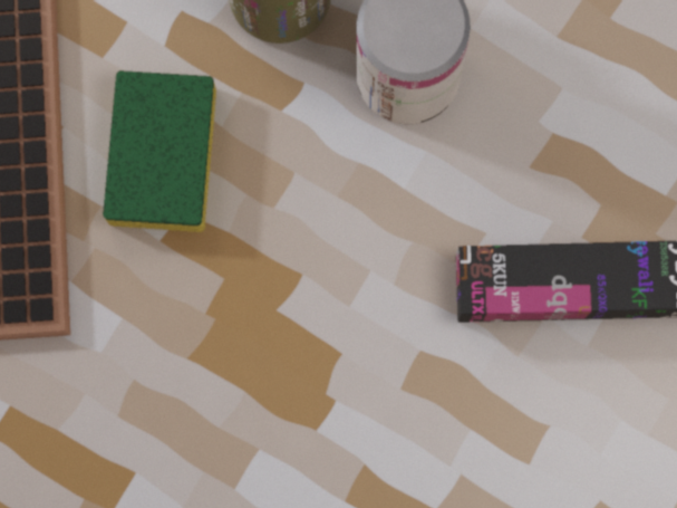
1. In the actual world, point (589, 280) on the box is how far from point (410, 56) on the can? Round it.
Just about 0.2 m.
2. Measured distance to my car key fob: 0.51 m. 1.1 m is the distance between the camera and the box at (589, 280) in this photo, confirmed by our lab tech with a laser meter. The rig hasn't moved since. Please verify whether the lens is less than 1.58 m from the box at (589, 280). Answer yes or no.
Yes.
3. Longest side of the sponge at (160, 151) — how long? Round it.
It's 0.11 m long.
